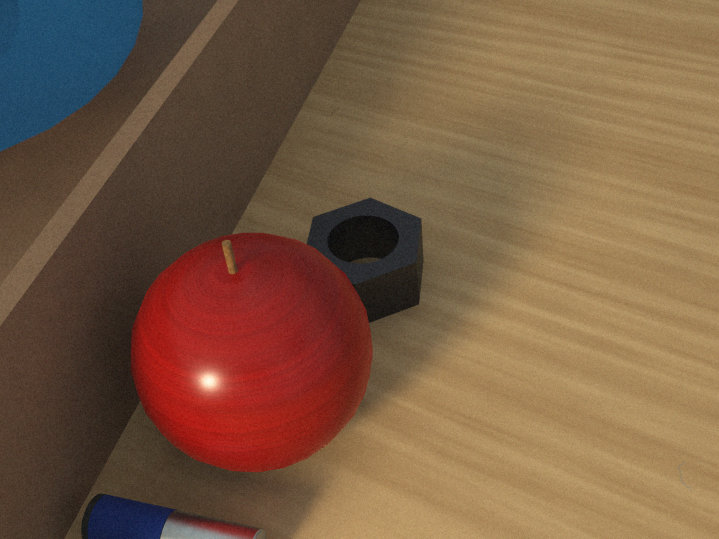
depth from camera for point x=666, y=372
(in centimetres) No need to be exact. 30 cm
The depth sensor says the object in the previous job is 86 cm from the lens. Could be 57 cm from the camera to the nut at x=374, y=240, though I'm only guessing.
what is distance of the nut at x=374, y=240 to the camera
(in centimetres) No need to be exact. 34 cm
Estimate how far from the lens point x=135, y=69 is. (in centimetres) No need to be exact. 45 cm
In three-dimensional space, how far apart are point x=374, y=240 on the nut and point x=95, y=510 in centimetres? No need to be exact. 14 cm
